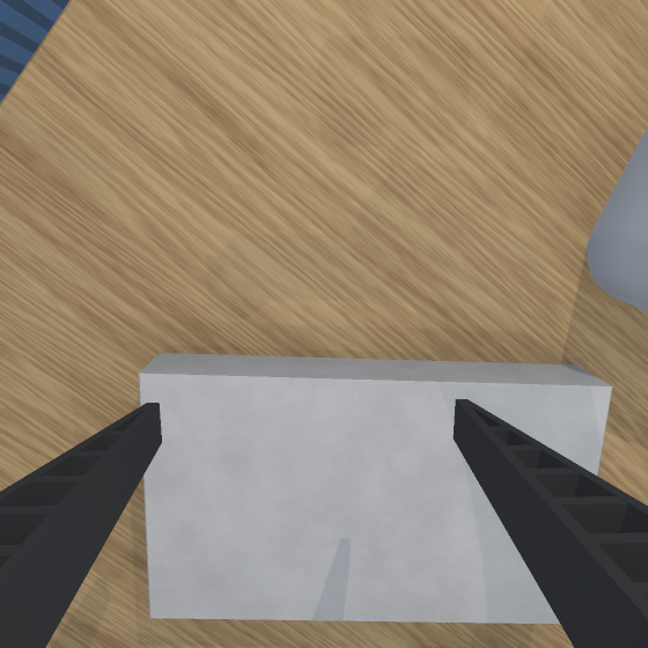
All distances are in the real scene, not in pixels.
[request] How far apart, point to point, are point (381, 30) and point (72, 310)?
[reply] About 219 mm apart.
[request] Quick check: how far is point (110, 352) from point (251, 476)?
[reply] It's about 107 mm.
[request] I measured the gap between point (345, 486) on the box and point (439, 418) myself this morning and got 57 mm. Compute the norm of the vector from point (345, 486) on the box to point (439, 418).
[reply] It's 57 mm, as stated.
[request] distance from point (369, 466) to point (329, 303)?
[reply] 85 mm
